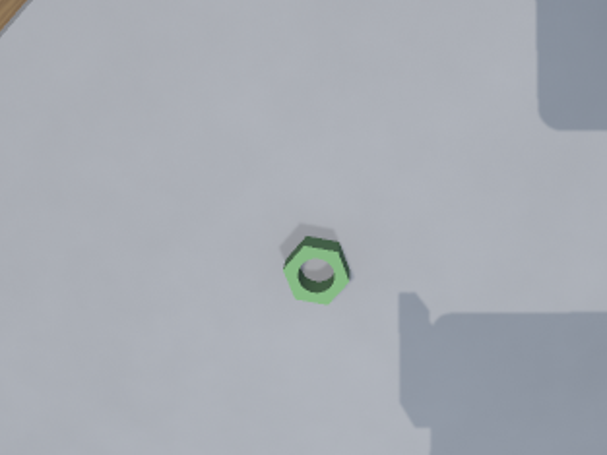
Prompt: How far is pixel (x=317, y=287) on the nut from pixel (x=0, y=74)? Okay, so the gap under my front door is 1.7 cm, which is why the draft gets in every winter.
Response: 15.9 cm

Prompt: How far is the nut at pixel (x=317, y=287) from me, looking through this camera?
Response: 38.3 cm

